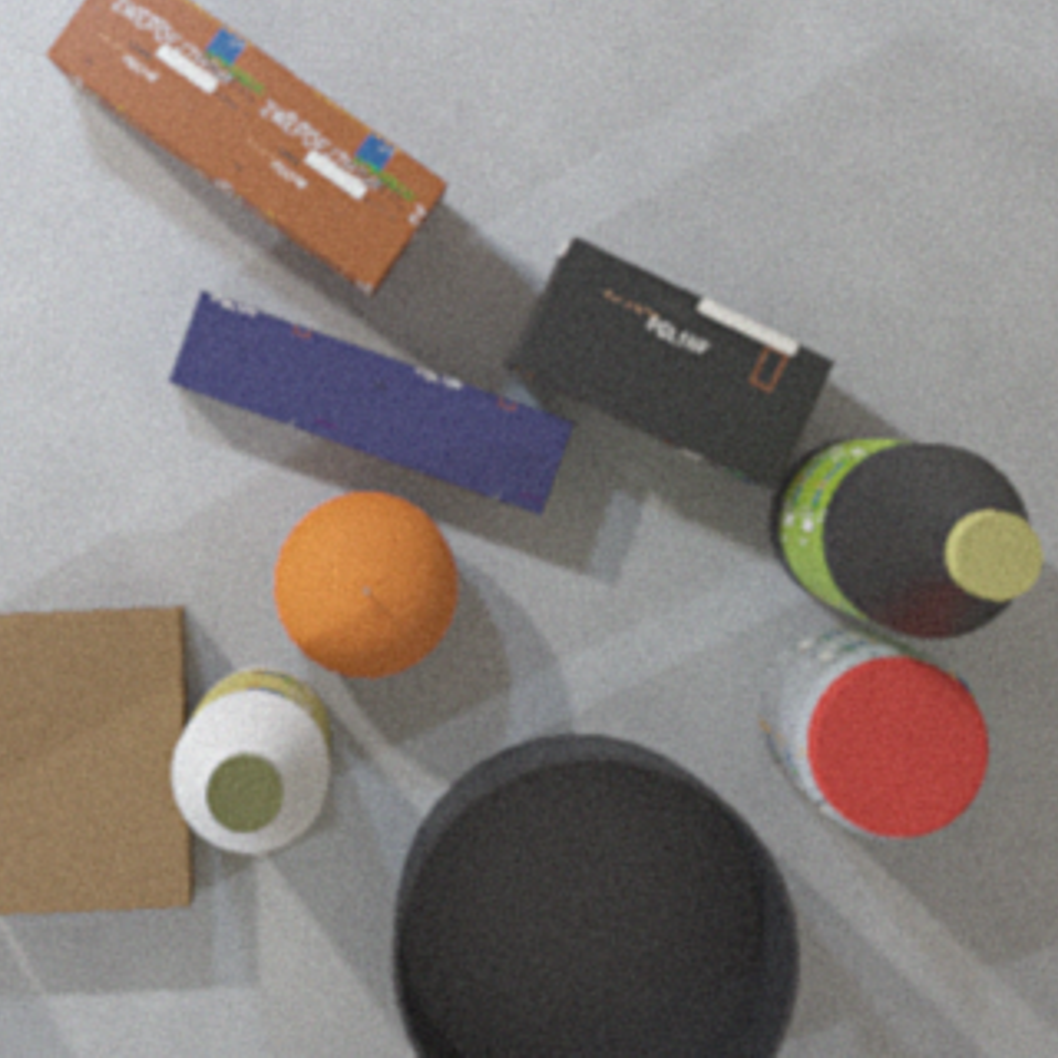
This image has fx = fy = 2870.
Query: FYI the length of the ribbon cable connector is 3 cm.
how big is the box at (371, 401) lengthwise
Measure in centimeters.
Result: about 17.3 cm
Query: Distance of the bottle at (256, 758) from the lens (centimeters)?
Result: about 109.1 cm
